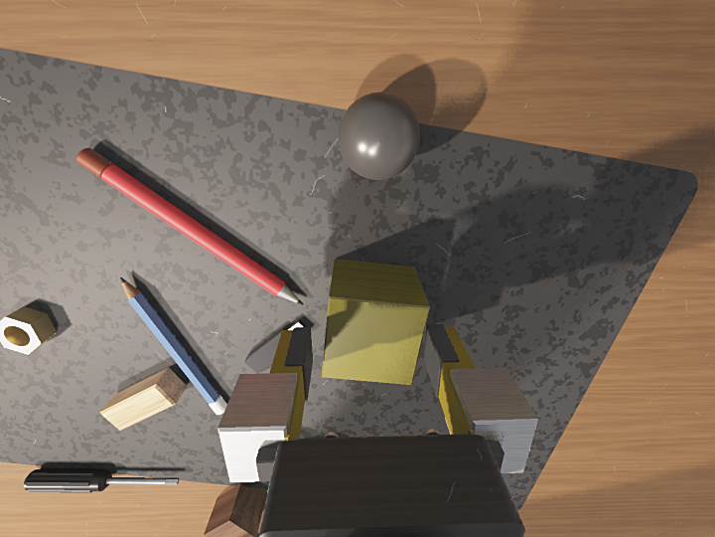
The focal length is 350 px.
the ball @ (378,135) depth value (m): 0.153
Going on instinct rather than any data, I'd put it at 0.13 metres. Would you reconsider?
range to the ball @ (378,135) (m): 0.153
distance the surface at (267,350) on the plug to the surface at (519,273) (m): 0.176
